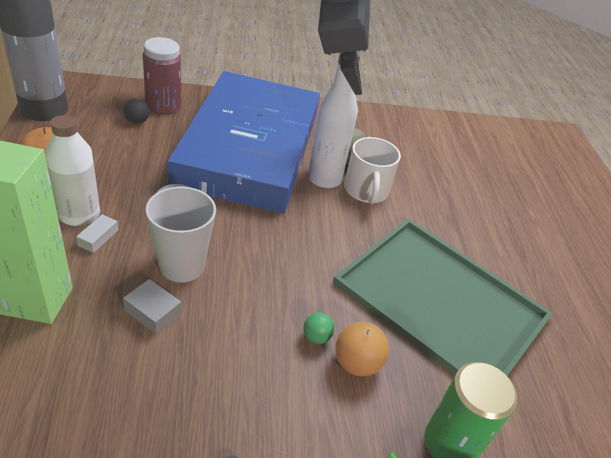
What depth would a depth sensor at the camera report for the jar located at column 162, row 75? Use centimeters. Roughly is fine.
Roughly 100 centimeters from the viewpoint.
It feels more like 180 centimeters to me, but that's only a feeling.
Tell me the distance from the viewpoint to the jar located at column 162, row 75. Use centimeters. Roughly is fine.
It's roughly 100 centimeters from the lens.
